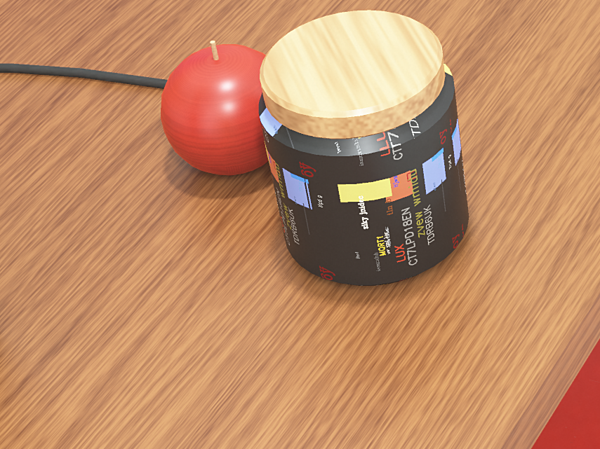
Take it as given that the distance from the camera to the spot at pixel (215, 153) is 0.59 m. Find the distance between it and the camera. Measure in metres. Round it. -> 0.59
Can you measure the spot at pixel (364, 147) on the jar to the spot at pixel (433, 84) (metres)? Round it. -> 0.03
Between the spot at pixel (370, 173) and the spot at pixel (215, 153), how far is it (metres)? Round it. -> 0.09
